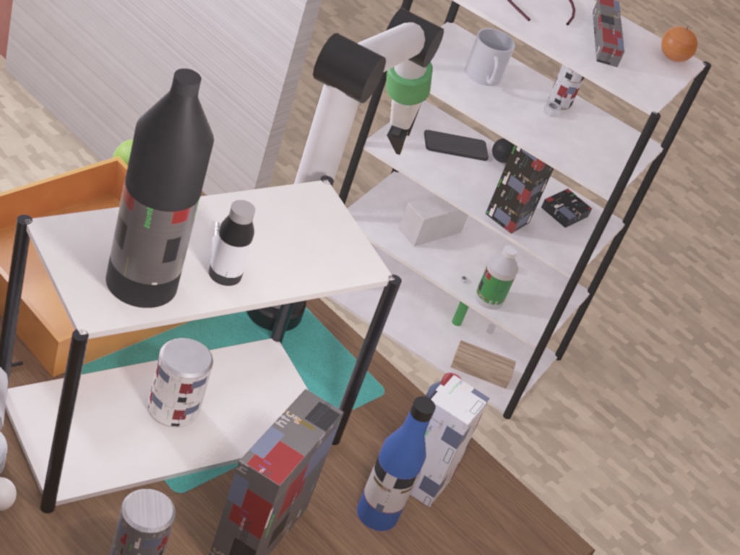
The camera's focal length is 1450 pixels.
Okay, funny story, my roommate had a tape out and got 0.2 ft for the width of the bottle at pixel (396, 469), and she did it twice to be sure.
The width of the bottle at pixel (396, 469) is 0.2 ft.
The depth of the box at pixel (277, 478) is 6 ft.
